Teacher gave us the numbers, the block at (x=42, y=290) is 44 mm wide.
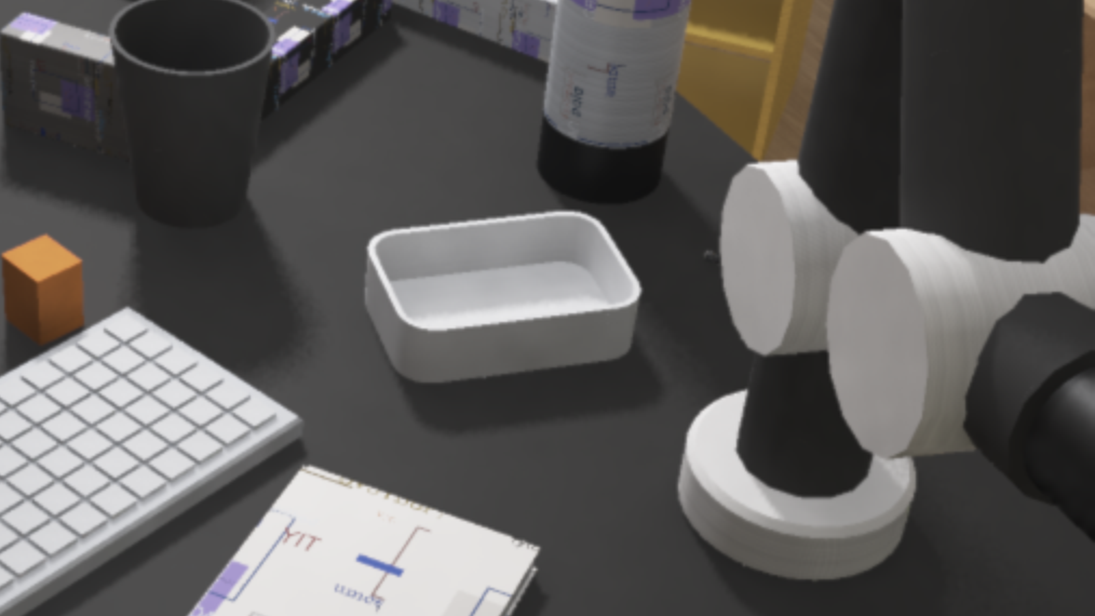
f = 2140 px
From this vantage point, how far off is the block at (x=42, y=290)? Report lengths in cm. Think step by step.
Physical size = 4.4 cm (given)
Endpoints: (5, 292), (81, 288)
Apparent size = √((81 − 5)² + (292 − 288)²) = 76 px
Distance = focal length × physical size / apparent size = 2140 × 4.4 / 76 = 123.9 cm
